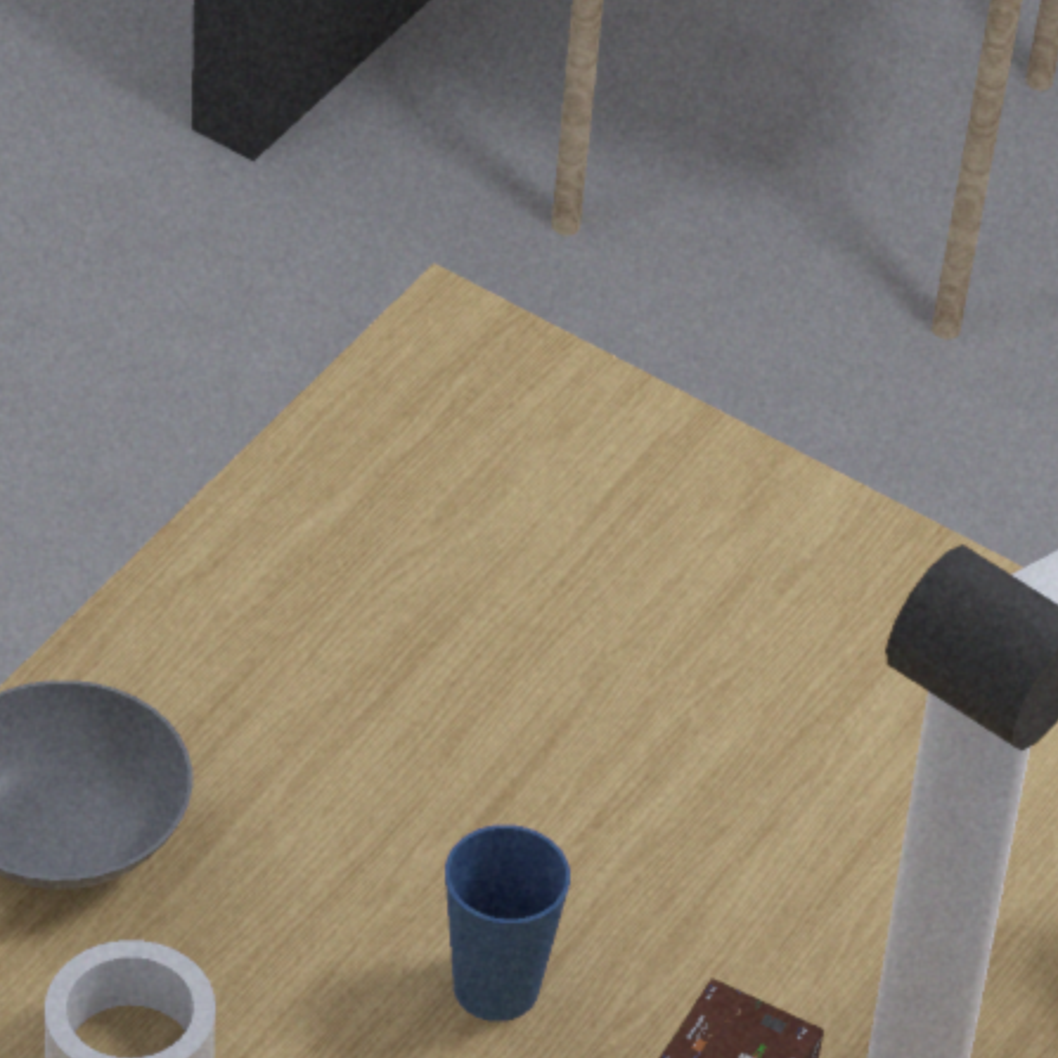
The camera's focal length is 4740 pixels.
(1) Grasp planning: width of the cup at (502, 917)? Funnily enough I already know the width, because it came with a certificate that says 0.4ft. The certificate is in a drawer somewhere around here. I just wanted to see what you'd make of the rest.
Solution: 0.4ft
